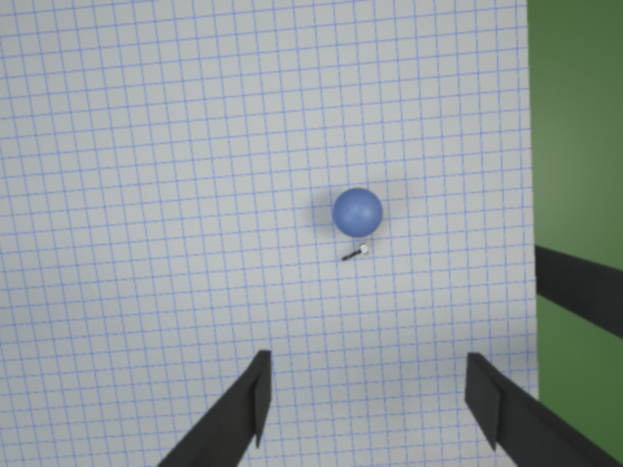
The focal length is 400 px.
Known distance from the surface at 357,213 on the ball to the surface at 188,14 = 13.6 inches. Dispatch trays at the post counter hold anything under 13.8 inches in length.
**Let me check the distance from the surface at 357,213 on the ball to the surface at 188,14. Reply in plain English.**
I get 13.6 inches.

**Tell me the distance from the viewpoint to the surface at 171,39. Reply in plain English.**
It's 21.2 inches away.

